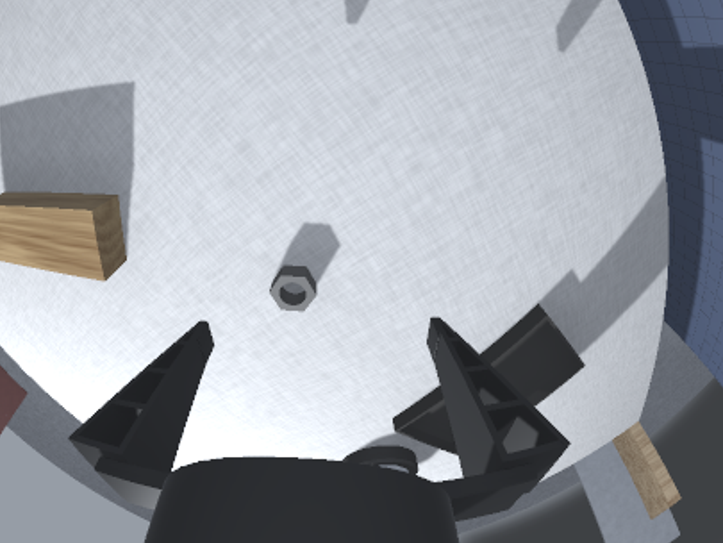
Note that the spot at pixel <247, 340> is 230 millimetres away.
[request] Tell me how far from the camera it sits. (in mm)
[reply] 230 millimetres
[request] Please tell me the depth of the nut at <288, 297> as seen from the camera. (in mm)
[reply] about 207 millimetres
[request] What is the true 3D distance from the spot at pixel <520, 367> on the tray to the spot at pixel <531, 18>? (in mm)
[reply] about 273 millimetres
